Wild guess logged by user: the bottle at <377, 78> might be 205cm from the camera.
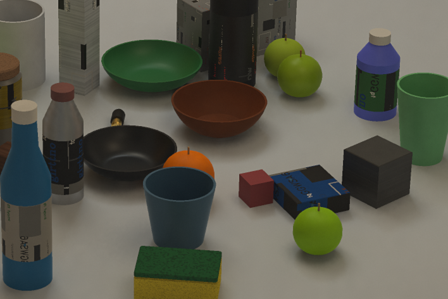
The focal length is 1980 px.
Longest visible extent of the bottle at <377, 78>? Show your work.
Depth ≈ 274.2 cm
Opposite edges: (374, 121), (380, 28)
Apparent span = √((380 - 374)² + (121 - 28)²) = 93 px
Physical span = depth × apparent span / focal length = 274.2 × 93 / 1980 = 12.9 cm
